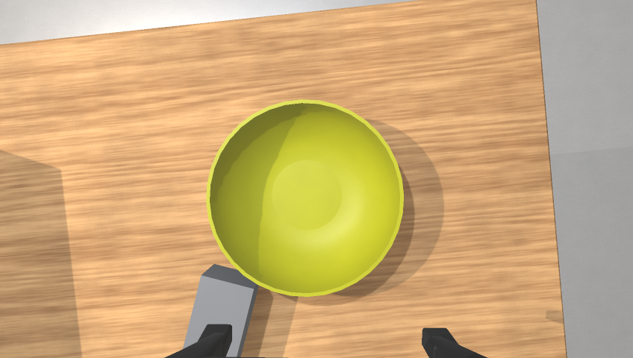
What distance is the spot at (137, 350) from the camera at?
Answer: ~418 mm.
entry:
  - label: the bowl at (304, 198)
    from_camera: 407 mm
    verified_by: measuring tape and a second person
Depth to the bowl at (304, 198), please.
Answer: 407 mm.
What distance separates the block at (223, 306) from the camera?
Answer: ~371 mm.
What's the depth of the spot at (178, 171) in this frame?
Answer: ~413 mm.
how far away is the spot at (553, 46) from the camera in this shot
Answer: ~1285 mm.
